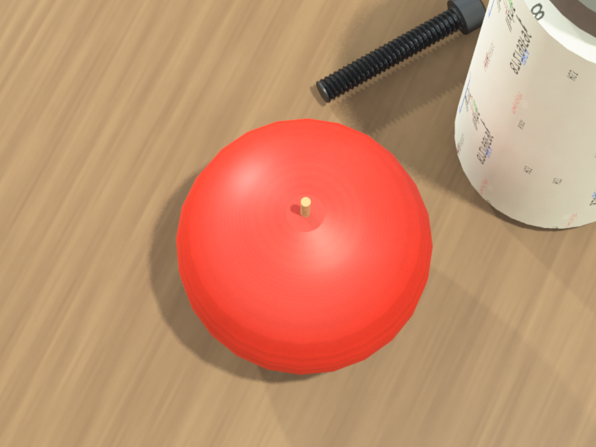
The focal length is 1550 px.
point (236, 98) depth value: 49.2 centimeters
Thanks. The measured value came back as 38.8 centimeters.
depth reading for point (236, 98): 38.8 centimeters
